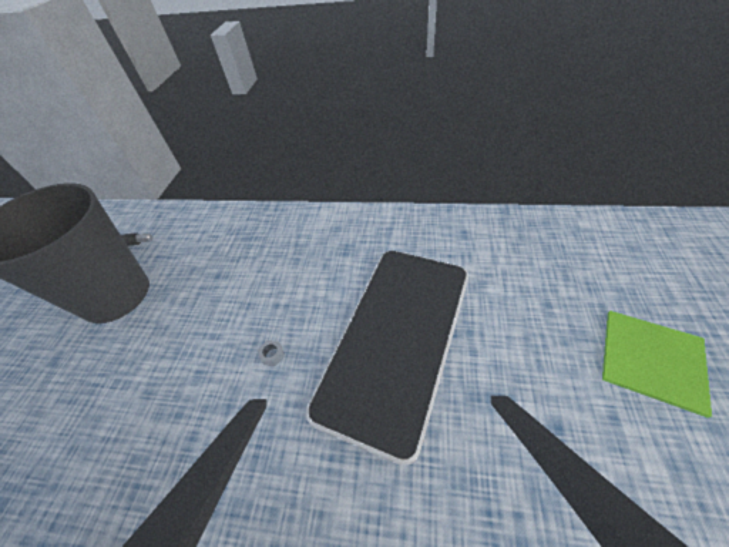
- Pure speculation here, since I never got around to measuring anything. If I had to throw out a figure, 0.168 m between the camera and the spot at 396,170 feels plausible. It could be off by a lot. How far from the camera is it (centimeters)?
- 172.3 cm
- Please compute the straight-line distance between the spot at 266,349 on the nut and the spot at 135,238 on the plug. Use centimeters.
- 19.8 cm
